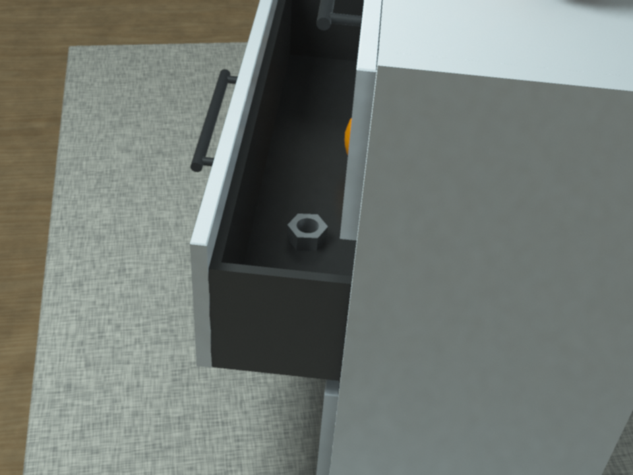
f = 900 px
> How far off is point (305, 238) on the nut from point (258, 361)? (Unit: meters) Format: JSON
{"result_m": 0.145}
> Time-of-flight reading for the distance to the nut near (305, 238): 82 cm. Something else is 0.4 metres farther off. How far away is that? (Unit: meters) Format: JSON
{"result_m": 1.22}
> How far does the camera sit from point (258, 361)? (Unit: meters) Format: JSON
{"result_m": 0.72}
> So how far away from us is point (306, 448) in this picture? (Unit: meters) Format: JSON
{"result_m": 0.878}
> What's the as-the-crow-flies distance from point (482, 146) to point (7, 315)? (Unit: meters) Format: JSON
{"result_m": 1.759}
